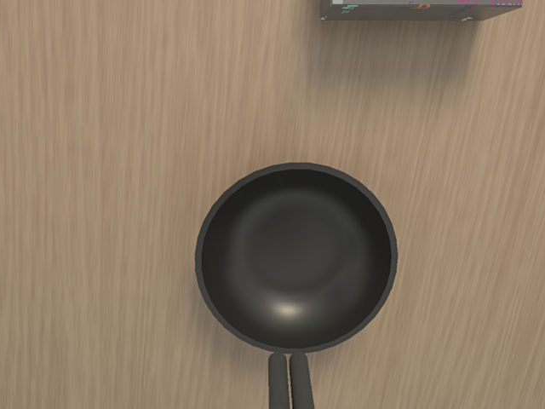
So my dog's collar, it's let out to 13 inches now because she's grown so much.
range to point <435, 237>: 9.1 inches
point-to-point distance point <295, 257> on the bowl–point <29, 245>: 5.4 inches
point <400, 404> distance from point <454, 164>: 5.5 inches
